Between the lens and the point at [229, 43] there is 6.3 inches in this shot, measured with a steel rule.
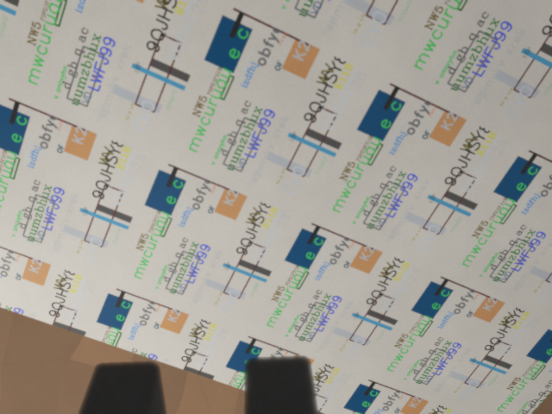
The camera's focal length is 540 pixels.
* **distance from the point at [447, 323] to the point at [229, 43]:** 5.1 inches
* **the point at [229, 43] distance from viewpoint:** 6.3 inches
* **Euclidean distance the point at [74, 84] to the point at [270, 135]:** 2.5 inches
